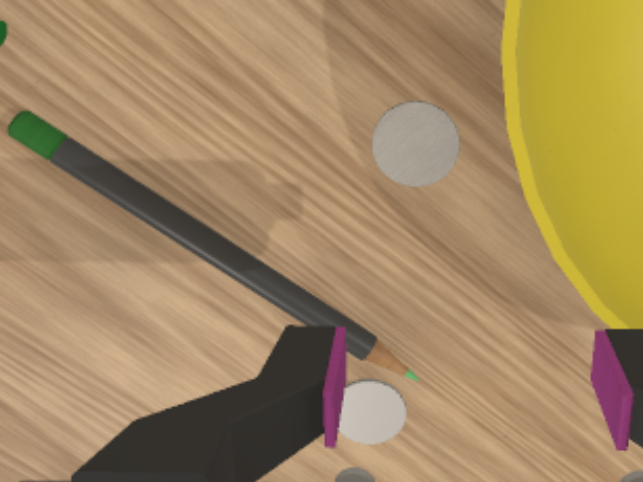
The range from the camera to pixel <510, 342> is 24.3 cm.
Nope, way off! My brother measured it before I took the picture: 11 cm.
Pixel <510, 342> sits 11 cm from the camera.
